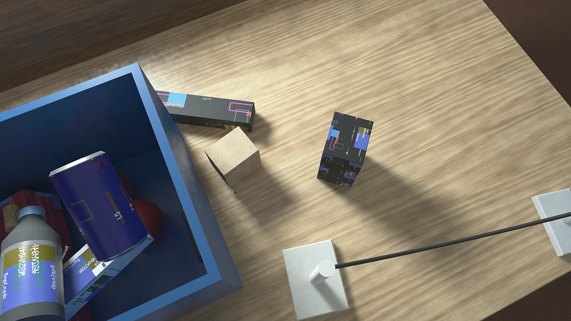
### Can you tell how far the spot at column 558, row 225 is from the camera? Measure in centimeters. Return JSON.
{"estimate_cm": 63.5}

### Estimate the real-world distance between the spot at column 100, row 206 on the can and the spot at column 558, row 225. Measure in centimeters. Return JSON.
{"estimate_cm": 68.7}

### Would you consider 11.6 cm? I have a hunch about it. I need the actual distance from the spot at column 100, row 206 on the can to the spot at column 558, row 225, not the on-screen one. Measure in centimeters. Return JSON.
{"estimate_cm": 68.7}

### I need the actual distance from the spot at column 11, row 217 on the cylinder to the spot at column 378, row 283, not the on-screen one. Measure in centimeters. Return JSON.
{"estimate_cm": 55.6}

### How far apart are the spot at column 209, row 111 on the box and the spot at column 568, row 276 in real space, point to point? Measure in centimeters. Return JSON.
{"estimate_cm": 122.8}

